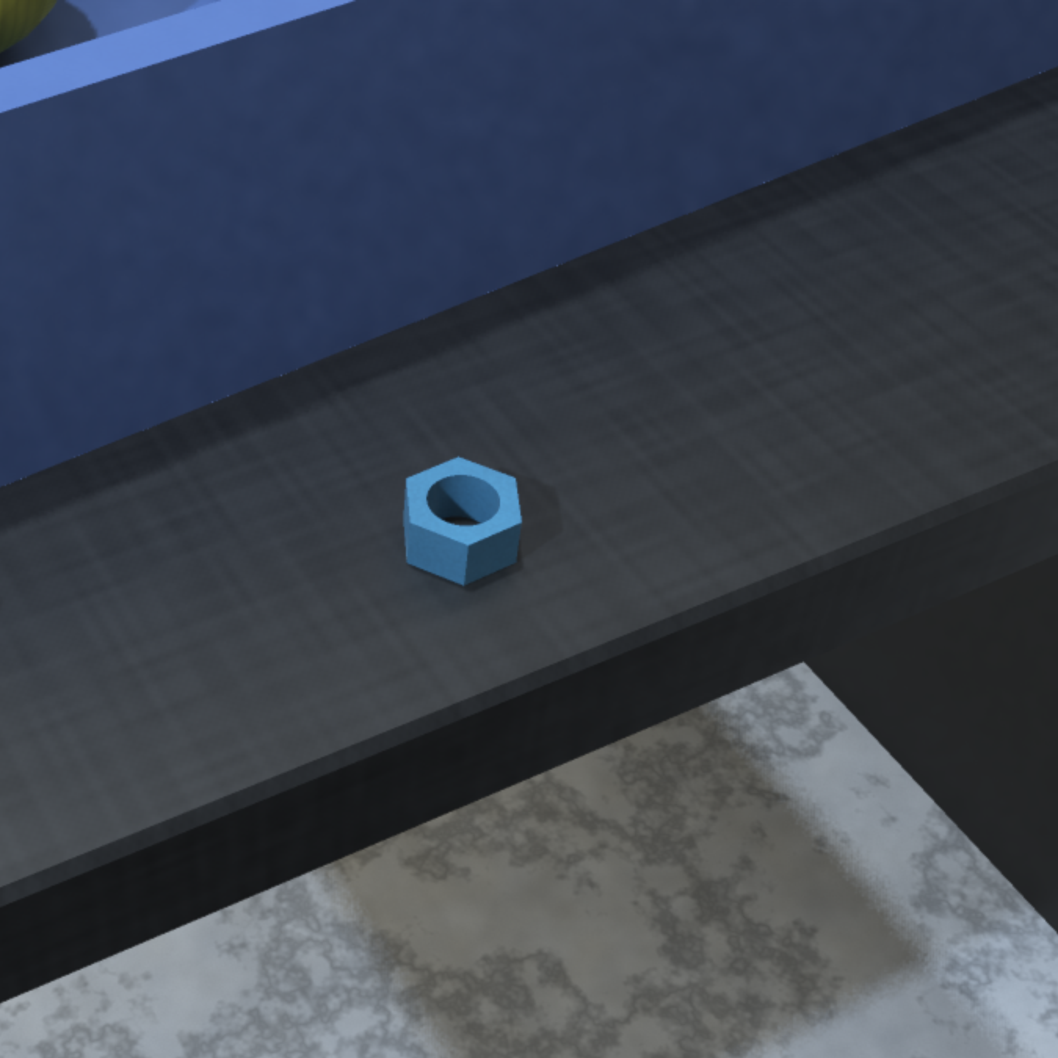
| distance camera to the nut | 13 inches |
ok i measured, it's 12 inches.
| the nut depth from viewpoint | 12 inches |
